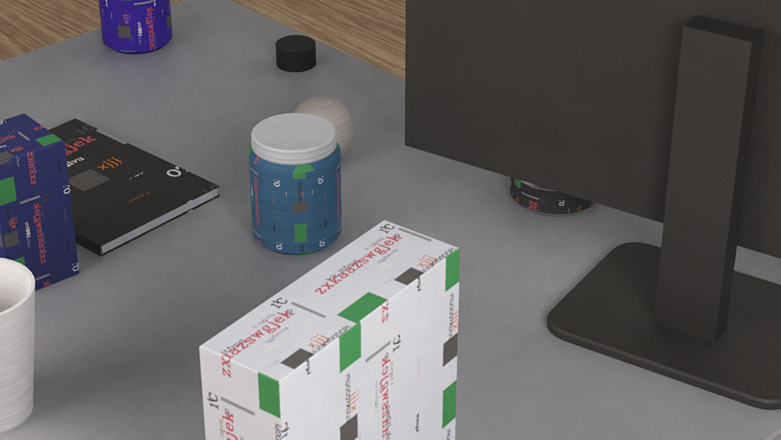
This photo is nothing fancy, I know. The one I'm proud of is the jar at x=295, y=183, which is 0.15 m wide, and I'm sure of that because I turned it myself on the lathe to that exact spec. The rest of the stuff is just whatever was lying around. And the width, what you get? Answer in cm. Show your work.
Real span ≈ 15.0 cm (from the question)
So the width is 15.0 cm.
